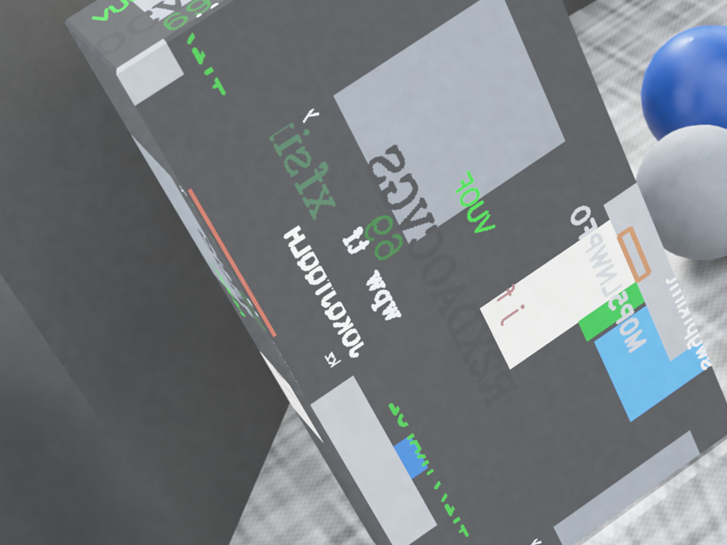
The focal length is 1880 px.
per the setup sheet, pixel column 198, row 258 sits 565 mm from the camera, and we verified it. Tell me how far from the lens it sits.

565 mm

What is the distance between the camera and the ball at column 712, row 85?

Approx. 575 mm

